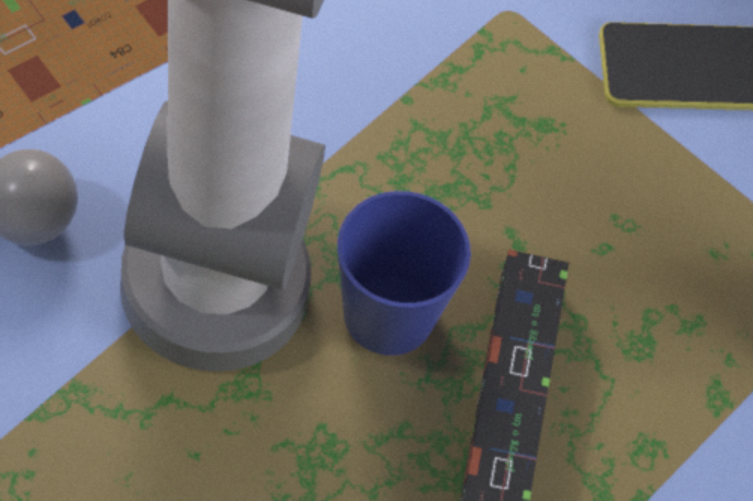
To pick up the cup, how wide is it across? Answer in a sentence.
The cup measures 0.09 metres across.

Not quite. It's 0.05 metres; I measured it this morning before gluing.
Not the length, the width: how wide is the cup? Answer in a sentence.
Edge to edge, the cup spans 0.05 metres.

